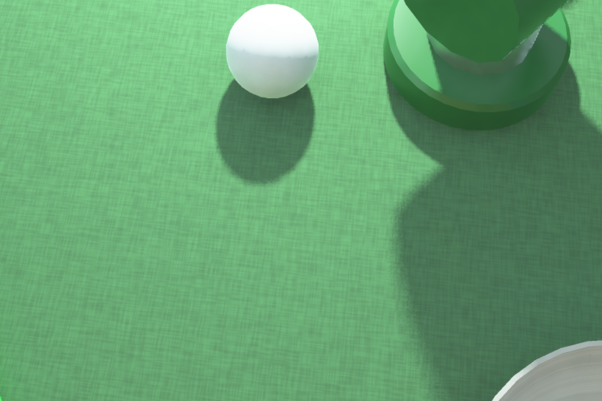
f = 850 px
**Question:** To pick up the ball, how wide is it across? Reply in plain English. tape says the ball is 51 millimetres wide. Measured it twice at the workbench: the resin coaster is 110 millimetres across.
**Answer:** 51 millimetres

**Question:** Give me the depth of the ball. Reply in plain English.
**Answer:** The camera is 463 millimetres from the ball.

